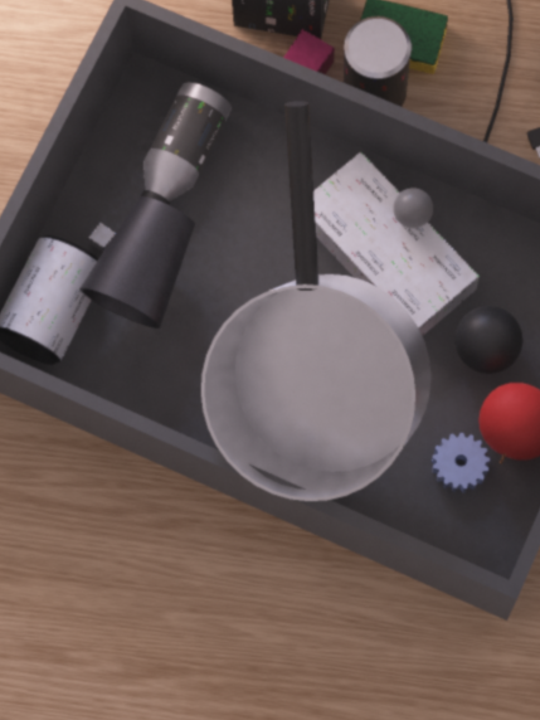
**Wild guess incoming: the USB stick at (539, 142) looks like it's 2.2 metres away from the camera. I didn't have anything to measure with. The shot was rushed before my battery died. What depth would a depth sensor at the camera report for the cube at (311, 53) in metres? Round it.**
2.4

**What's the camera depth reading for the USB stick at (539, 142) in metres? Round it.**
2.4

